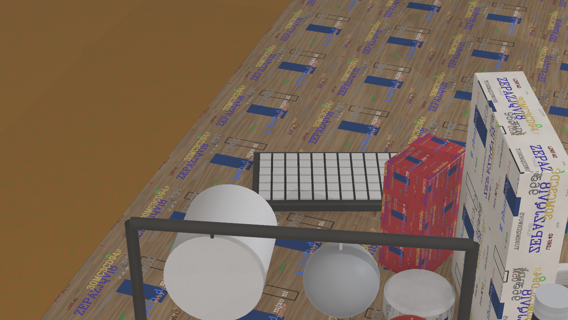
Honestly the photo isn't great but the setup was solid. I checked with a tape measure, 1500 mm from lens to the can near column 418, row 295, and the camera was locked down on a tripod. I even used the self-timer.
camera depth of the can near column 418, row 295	1500 mm
